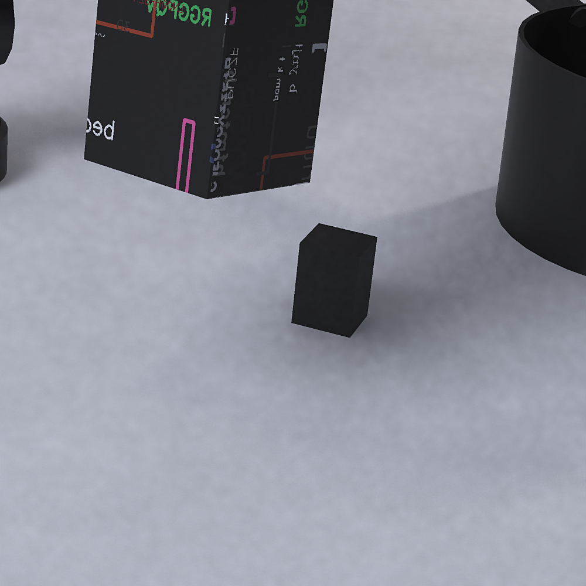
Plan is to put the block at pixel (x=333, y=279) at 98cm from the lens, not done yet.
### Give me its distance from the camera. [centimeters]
Its depth is about 85.4cm.

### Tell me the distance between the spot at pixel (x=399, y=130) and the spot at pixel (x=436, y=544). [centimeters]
About 50.1cm.

